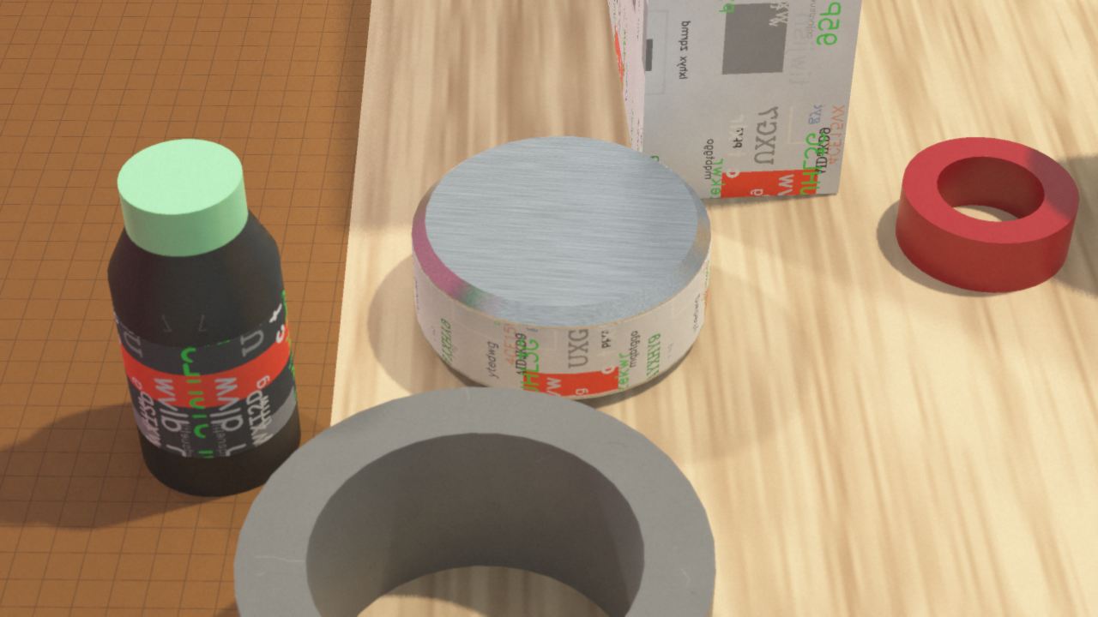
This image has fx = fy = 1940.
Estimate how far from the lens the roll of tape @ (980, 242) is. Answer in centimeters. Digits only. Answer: 56.4
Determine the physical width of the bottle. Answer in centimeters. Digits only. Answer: 4.2
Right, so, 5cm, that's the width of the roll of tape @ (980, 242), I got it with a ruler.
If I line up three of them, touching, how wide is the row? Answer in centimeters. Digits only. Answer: 15
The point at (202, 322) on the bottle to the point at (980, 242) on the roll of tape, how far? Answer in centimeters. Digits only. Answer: 22.5
